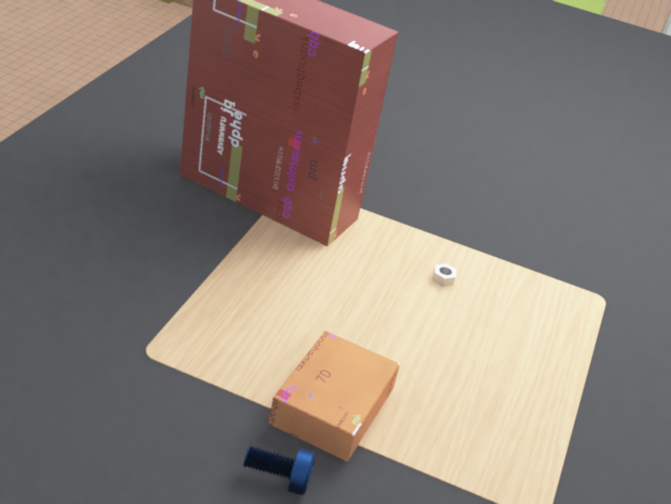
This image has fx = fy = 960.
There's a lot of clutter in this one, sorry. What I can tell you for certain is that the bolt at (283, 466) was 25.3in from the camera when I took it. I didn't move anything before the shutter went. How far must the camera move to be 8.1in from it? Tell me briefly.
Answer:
That would be 17.2in.
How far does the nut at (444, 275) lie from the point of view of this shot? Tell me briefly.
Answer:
33.6in from the camera.
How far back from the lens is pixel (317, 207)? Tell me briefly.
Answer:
That's 33.9in.
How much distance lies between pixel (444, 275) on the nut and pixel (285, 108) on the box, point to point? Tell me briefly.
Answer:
I get 8in.
